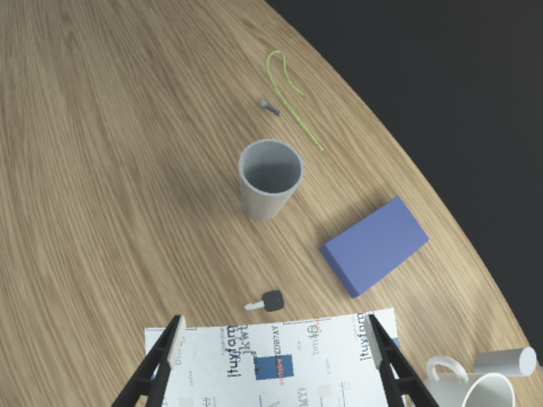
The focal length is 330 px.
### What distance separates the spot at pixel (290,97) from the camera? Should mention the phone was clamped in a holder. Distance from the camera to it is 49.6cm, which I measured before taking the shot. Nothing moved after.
49.6cm

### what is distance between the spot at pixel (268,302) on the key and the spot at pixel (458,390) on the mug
23.5cm

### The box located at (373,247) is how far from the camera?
38.5cm

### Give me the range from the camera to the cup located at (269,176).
39.7cm

